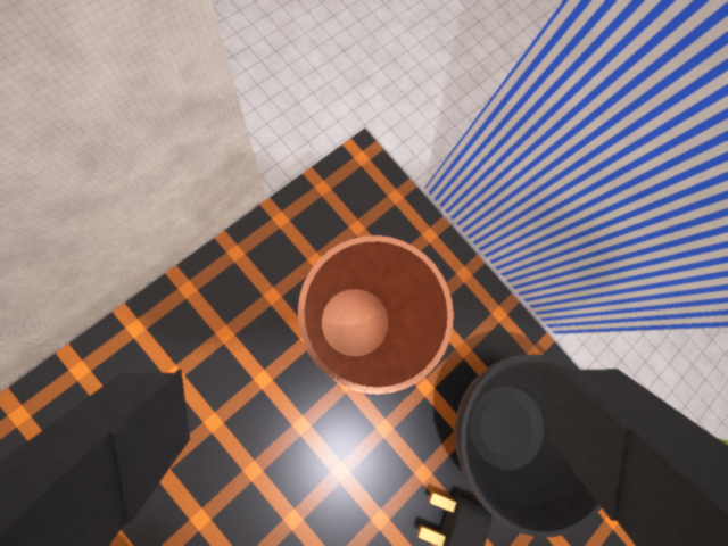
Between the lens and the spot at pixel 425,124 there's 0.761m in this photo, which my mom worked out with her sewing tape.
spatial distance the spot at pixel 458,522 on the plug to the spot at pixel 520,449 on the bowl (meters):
0.049
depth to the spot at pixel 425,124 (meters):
0.761
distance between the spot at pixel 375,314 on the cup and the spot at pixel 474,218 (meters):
0.522
